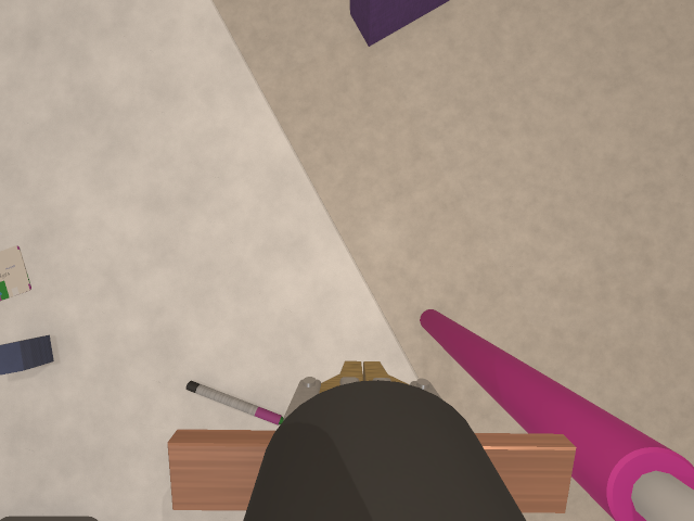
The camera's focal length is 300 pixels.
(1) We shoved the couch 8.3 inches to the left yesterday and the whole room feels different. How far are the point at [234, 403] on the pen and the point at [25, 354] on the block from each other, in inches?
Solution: About 8.8 inches, straight-line.
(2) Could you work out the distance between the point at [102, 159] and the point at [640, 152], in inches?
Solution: Roughly 67.9 inches.
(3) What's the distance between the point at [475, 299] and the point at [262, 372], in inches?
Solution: Somewhere around 43.2 inches.
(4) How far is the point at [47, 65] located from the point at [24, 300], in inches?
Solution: 10.6 inches or so.
